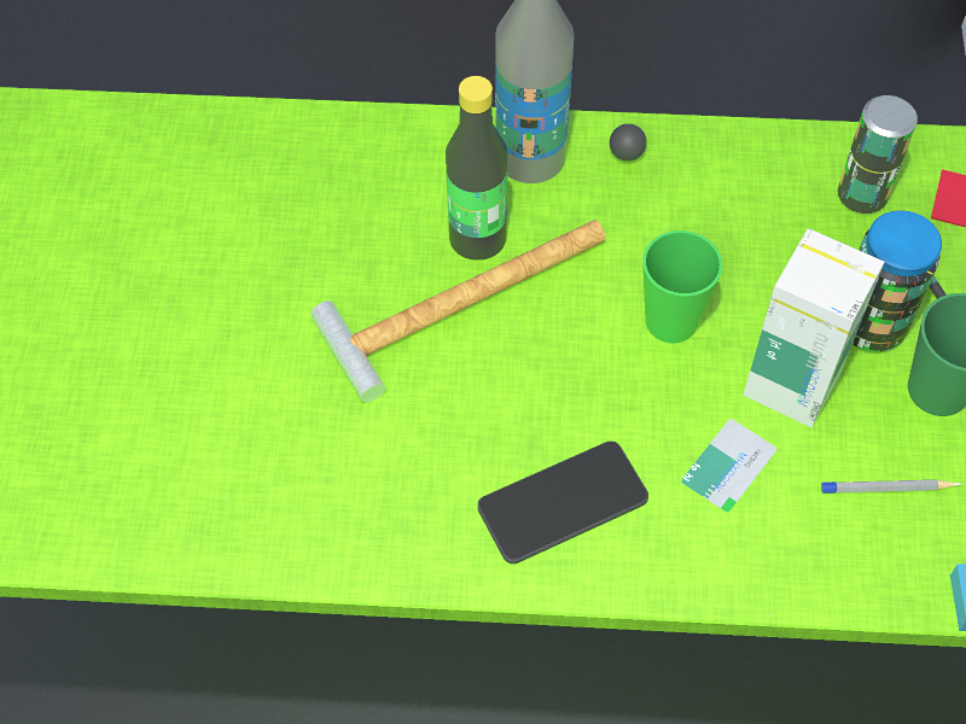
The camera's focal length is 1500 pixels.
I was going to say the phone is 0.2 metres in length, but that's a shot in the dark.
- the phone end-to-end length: 0.15 metres
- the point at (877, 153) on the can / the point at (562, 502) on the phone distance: 0.47 metres
